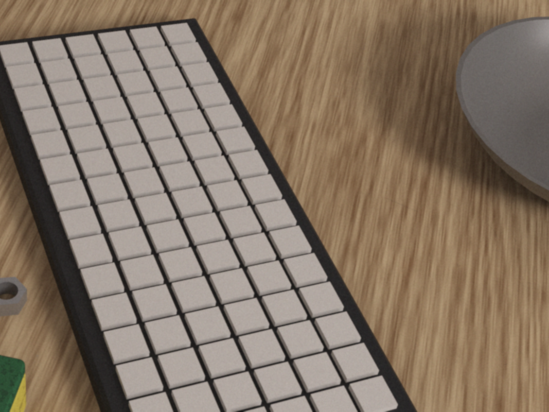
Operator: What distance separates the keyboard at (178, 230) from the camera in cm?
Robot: About 53.7cm.
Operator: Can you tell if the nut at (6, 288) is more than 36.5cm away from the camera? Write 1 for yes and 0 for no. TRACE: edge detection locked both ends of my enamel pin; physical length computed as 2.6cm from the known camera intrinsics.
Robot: 1
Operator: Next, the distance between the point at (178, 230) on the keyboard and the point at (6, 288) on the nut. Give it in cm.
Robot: Around 8.5cm, point to point.
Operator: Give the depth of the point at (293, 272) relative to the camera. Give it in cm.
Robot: Its depth is about 52.8cm.
